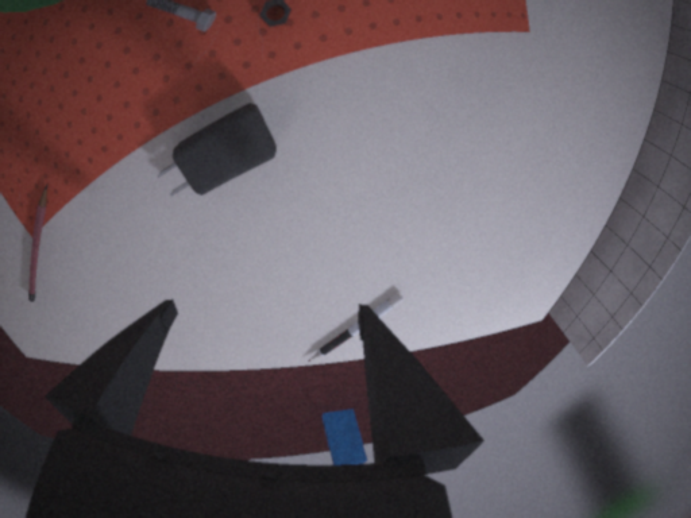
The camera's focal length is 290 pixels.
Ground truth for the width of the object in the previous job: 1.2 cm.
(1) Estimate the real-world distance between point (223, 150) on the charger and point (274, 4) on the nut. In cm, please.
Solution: 7.4
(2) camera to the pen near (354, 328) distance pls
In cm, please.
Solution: 25.2
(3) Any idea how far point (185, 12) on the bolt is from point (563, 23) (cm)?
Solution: 23.5
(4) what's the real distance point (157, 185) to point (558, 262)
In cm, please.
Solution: 40.5
